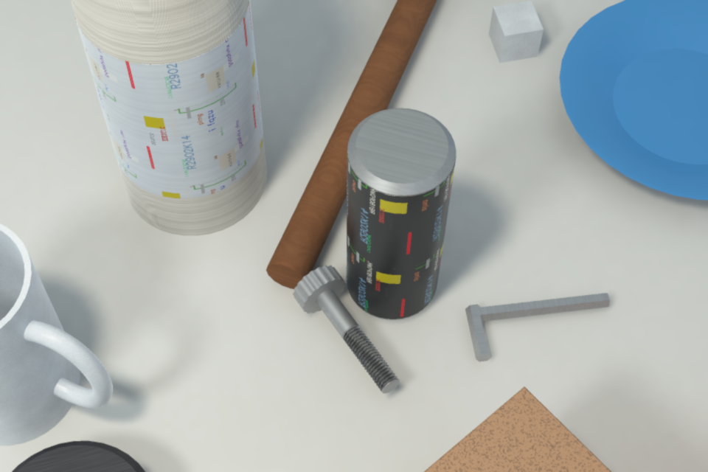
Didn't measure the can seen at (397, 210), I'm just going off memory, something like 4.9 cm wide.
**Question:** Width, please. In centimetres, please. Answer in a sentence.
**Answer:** In reality, the can seen at (397, 210) is 5.1 cm wide.

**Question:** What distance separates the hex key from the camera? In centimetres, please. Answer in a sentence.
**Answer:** The hex key is at a depth of 62.9 cm.

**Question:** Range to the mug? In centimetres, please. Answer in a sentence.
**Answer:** The distance between the lens and the mug is 54.2 cm.

